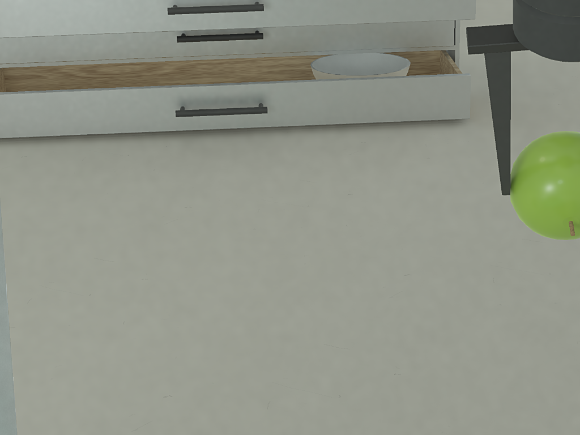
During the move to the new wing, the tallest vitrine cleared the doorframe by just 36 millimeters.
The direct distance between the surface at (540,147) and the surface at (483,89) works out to 1543 millimeters.
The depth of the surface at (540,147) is 724 millimeters.
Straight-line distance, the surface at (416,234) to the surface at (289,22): 514 millimeters.
